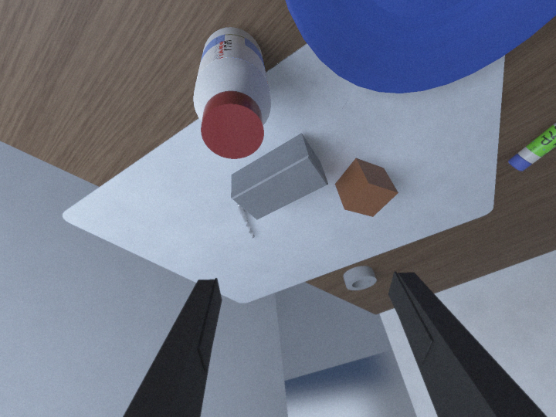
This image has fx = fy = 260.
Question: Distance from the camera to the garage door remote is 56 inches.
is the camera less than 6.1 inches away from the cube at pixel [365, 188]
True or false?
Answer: False.

